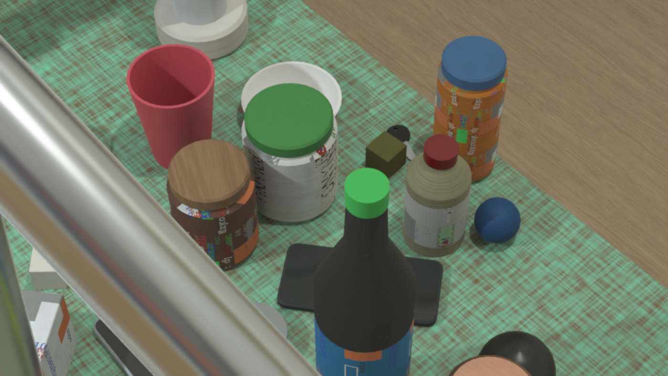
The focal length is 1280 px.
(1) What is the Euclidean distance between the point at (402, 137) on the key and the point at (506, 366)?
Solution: around 34.6 cm
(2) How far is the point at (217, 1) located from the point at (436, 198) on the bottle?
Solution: around 34.9 cm
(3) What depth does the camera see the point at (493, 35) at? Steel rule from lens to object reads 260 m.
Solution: About 259.1 cm, going by the photo. Is 260 m a typo?
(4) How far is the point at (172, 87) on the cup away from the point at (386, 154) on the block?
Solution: around 21.8 cm
